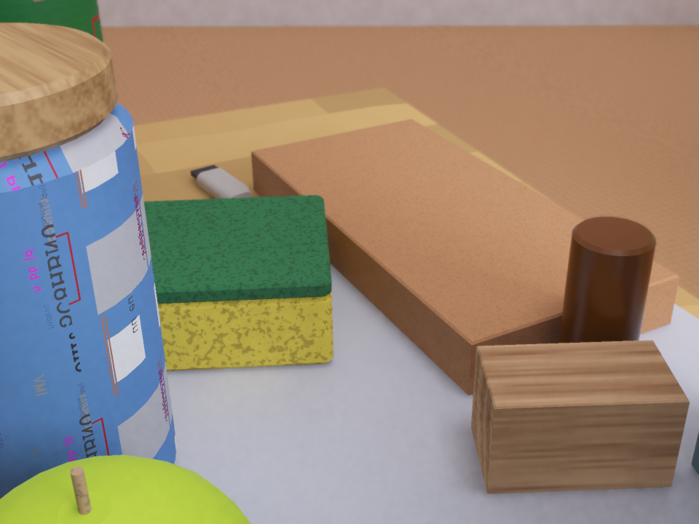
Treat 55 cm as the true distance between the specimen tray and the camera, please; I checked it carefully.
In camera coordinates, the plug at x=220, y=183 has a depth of 46.1 cm.
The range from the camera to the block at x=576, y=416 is 25.9 cm.
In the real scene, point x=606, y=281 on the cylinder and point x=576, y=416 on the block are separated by 4.8 cm, point to point.
